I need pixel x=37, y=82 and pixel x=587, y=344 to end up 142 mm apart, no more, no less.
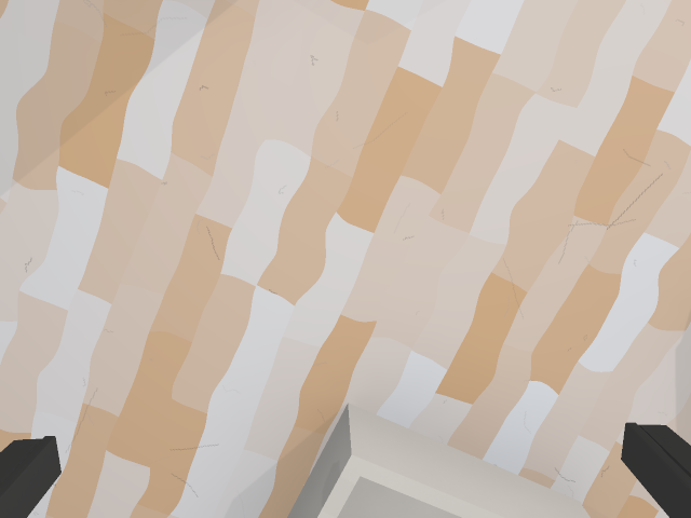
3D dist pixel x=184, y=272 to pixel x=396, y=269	64 mm
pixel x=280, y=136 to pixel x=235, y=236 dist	32 mm
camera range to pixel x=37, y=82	150 mm
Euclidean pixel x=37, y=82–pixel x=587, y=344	179 mm
